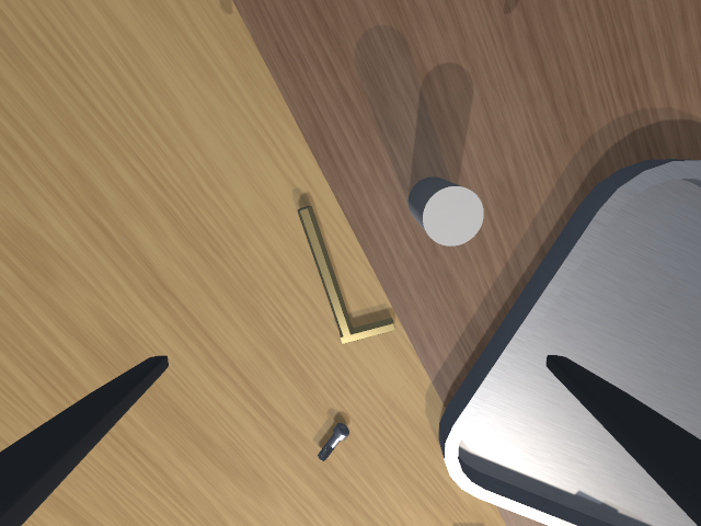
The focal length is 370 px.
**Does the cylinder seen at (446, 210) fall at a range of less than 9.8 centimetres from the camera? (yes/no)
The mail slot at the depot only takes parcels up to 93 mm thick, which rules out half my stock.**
no

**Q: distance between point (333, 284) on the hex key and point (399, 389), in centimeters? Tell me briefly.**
That's roughly 7.8 centimetres.

